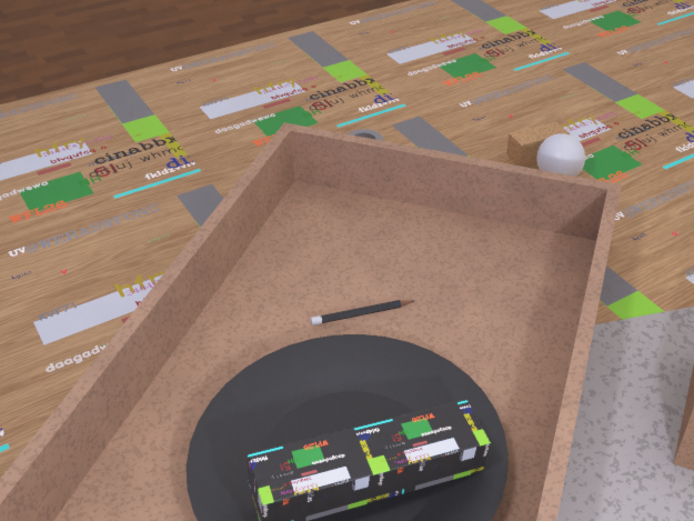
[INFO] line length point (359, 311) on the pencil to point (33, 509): 0.346 m
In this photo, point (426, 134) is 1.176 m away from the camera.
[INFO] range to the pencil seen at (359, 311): 0.896 m
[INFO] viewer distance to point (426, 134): 1.176 m
